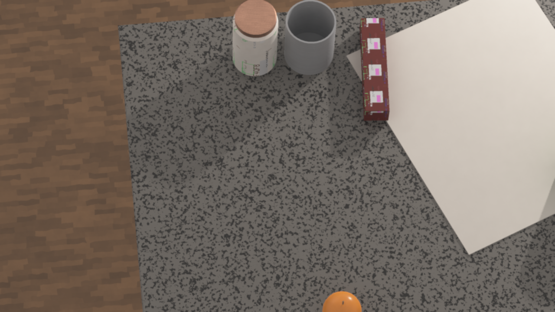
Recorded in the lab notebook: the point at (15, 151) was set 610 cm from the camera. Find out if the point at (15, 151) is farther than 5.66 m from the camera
yes

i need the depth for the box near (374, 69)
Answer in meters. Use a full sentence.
In camera coordinates, the box near (374, 69) has a depth of 4.97 m.

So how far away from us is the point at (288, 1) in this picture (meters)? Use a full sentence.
The z-distance from the camera to the point at (288, 1) is 6.34 m.

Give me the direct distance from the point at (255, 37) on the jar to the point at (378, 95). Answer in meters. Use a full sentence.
Going straight from the point at (255, 37) on the jar to the point at (378, 95) covers 0.31 m.

